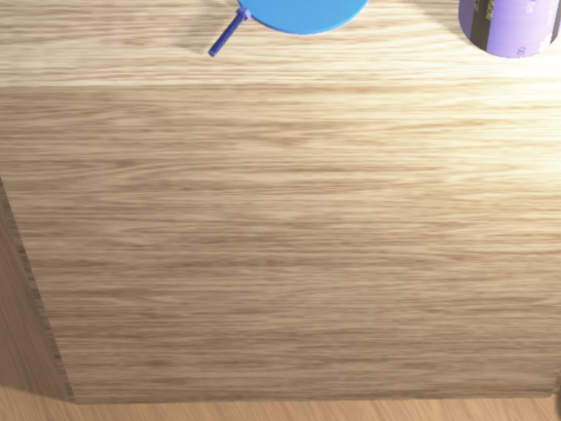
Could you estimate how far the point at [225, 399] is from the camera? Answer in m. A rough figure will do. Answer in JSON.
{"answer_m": 1.61}
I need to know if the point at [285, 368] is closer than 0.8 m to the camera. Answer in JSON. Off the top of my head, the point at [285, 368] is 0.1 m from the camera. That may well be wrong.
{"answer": false}
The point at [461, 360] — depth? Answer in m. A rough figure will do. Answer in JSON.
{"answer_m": 1.53}
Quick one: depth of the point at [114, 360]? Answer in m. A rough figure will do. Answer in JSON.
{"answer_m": 1.53}
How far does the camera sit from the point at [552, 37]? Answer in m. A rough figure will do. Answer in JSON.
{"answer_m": 1.13}
